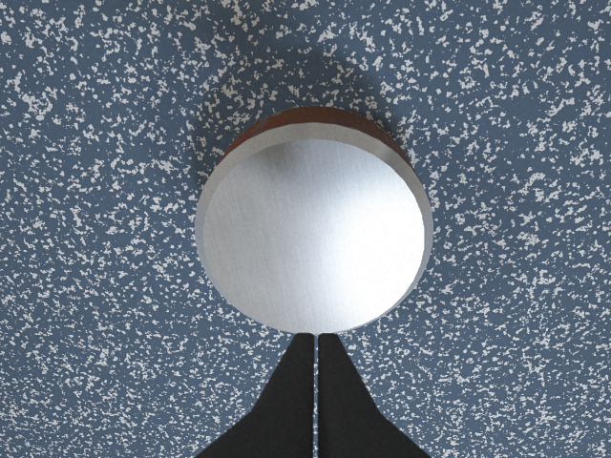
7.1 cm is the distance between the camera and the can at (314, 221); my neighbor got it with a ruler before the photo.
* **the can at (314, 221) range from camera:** 7.1 cm
